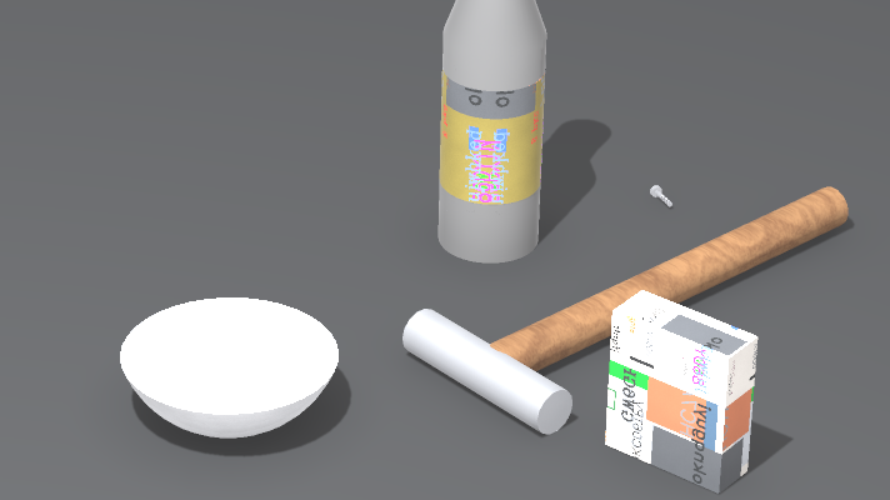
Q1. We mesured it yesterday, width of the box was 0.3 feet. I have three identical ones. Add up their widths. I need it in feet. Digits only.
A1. 0.9

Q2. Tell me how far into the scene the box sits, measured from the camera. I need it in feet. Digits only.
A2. 6.8

